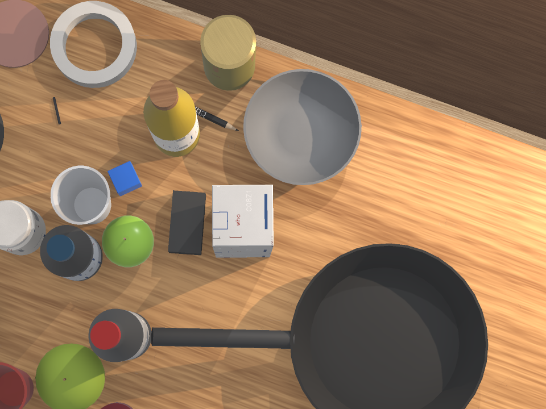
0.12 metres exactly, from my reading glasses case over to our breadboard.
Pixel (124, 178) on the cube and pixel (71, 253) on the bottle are 0.16 metres apart.
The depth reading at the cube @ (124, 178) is 1.35 metres.
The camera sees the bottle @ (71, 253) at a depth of 1.23 metres.
